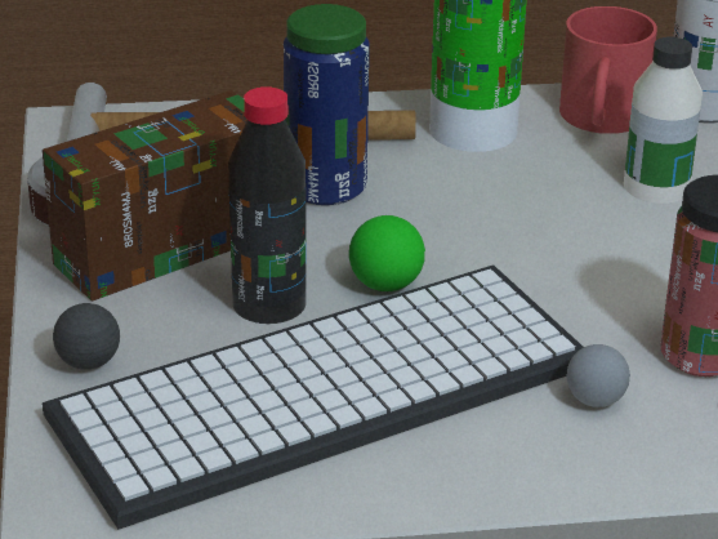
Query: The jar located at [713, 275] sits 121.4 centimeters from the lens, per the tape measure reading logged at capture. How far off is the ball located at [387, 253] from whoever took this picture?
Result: 131.4 centimeters.
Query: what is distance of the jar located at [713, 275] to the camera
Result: 121.4 centimeters.
